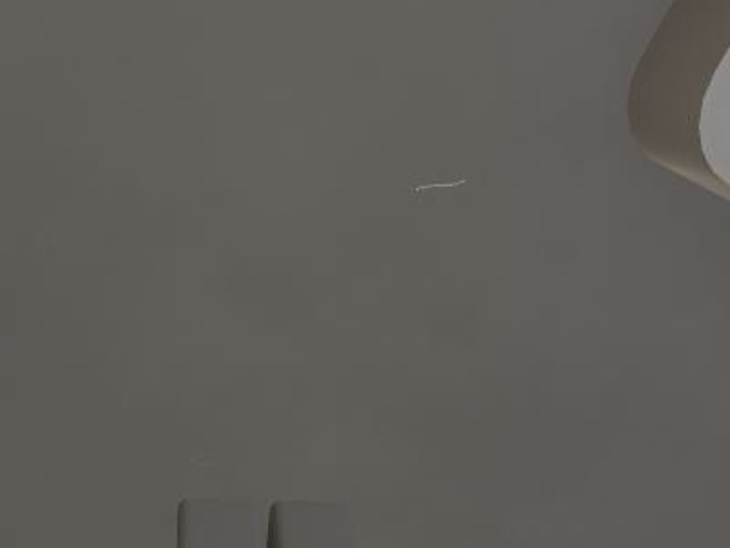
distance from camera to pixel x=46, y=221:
214 mm.
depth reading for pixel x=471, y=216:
254 mm.
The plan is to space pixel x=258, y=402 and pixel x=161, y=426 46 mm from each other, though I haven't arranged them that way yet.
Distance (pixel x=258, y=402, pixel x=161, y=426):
27 mm.
